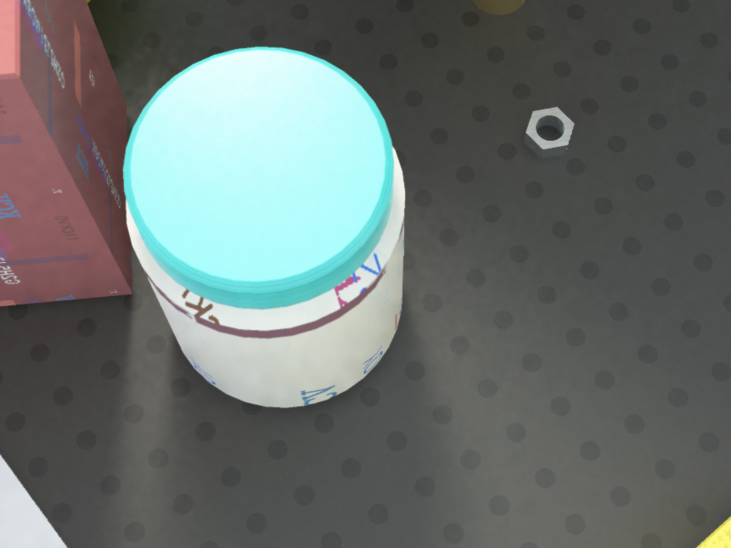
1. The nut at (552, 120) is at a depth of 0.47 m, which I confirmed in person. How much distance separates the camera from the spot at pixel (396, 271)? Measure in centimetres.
39cm
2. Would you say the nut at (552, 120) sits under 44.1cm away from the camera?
No
